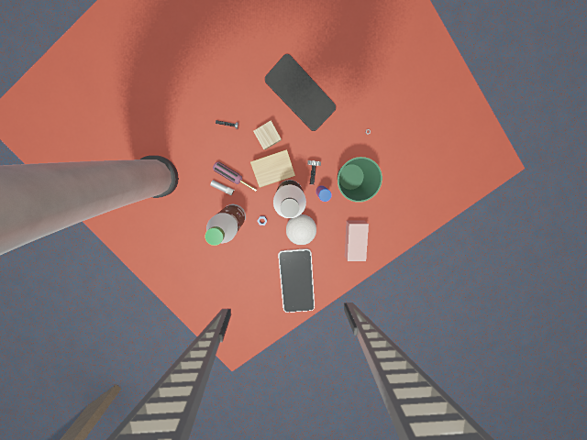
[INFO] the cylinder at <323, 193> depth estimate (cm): 53.6
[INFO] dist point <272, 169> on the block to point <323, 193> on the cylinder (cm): 11.4
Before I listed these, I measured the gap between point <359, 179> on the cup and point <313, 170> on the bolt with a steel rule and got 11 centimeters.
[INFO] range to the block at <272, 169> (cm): 55.9
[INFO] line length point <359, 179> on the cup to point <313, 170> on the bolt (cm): 11
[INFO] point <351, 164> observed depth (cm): 59.8
